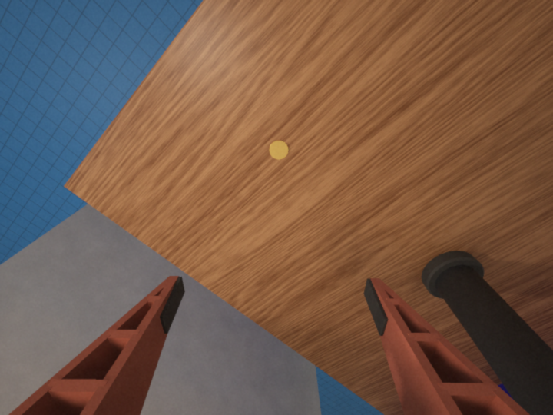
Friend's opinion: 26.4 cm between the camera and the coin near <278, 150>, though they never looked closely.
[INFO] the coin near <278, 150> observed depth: 34.6 cm.
